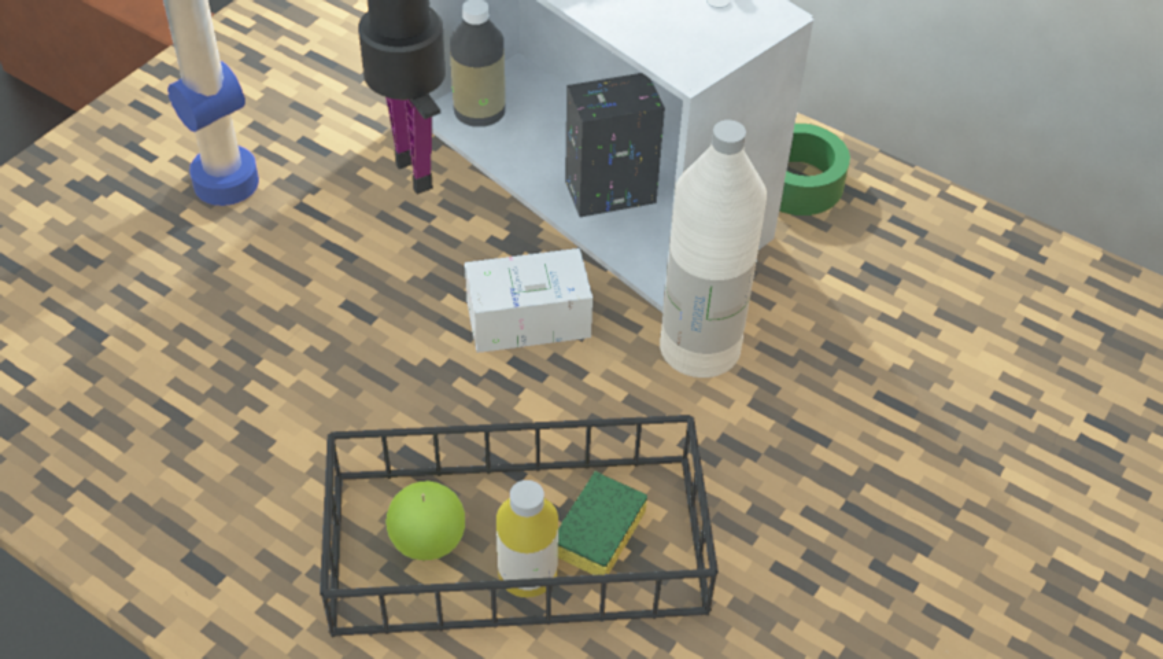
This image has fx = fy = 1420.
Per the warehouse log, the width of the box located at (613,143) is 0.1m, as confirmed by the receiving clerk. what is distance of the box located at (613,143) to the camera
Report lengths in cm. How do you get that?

Physical size = 10.0 cm (your figure)
Edge pixels: (565, 145), (660, 145)
Apparent size = 660 - 565 = 95 px
Depth = focal length · physical size / apparent size = 1420 · 10.0 / 95 = 149.5 cm
